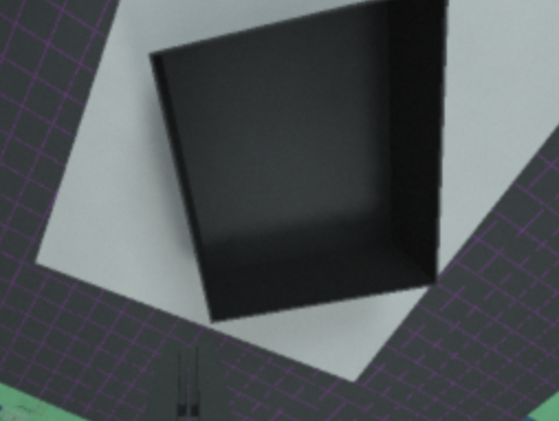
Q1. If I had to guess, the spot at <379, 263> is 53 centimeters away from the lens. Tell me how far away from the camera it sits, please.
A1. 39.4 centimeters

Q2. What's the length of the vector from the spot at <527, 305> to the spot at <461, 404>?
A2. 13.7 centimeters

